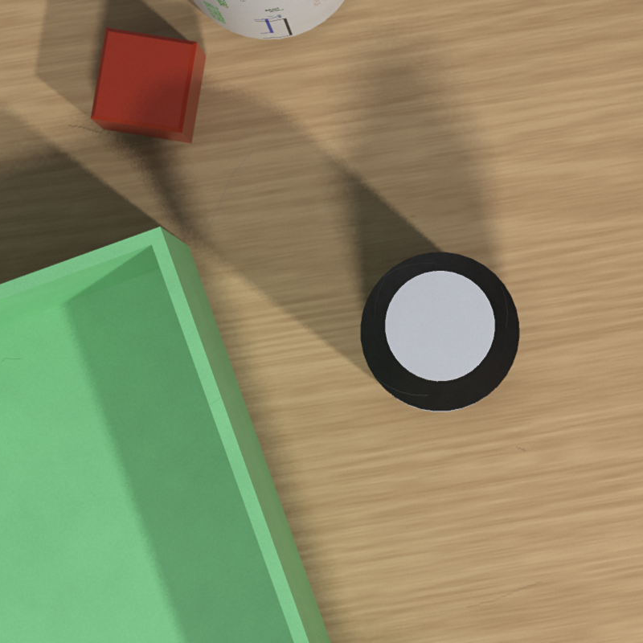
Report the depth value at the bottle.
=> 597 millimeters
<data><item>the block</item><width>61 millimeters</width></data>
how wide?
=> 61 millimeters
